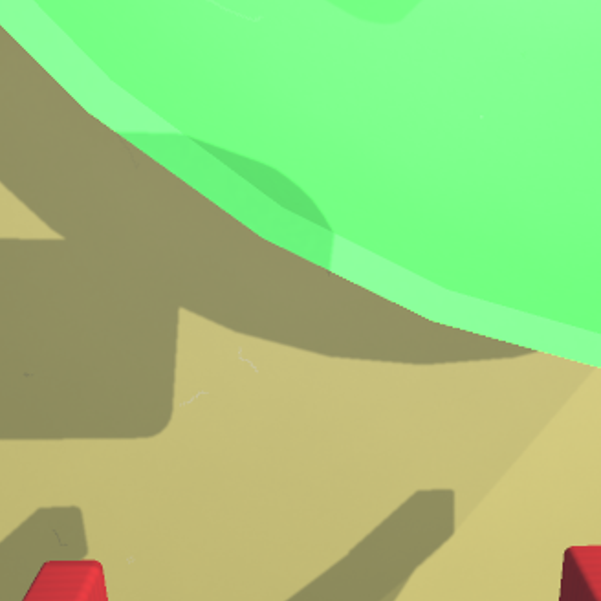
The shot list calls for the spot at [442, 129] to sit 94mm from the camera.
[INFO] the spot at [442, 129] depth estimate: 91mm
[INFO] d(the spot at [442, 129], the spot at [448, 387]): 55mm
